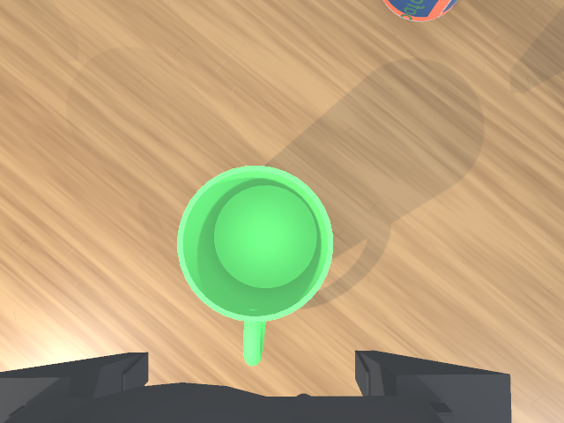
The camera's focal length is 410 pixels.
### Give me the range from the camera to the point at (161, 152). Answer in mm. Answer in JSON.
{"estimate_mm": 325}

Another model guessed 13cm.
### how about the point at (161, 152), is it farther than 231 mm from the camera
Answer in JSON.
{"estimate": true}

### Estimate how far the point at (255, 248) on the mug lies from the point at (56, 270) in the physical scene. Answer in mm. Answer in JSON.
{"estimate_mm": 158}

